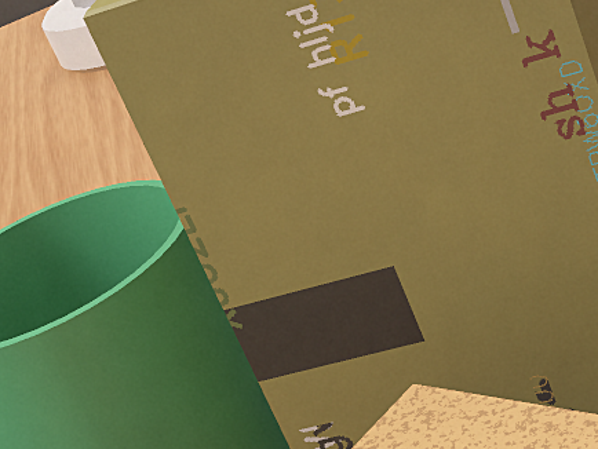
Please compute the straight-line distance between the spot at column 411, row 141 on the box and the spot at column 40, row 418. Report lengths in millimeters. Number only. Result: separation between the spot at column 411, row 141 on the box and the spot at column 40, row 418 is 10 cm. 100
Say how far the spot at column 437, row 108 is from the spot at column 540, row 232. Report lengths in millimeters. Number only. 27
